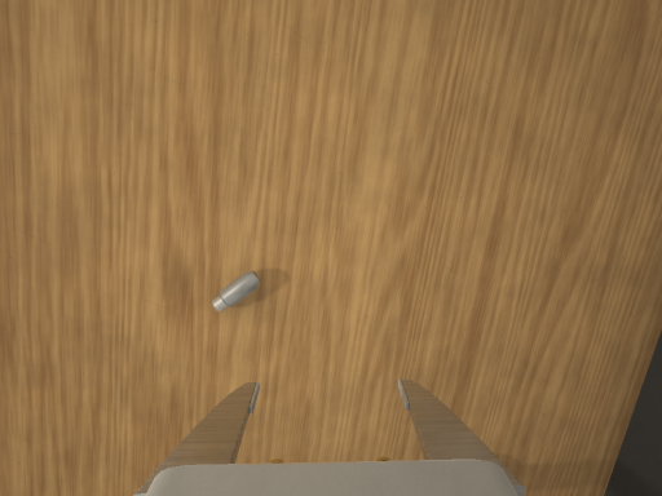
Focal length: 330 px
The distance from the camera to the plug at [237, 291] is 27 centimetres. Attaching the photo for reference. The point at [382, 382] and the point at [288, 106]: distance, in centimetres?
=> 27.8 centimetres.
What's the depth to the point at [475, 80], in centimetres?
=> 29.7 centimetres.
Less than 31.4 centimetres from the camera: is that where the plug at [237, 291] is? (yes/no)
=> Yes.
